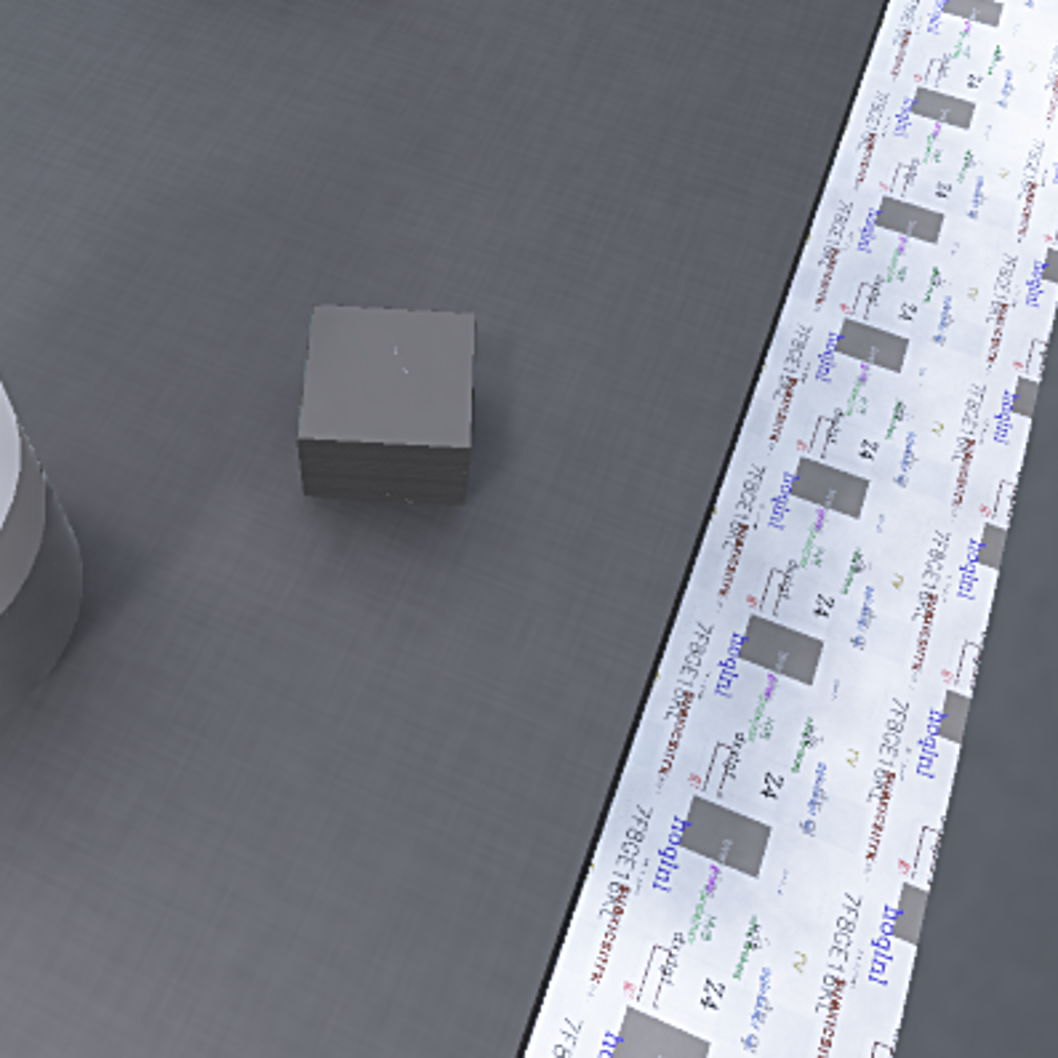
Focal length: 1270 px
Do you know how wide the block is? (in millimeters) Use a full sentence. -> The span of the block from edge to edge is 41 mm.
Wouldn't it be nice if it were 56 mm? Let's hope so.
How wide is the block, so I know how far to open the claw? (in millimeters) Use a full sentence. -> The true width of the block is 41 mm.
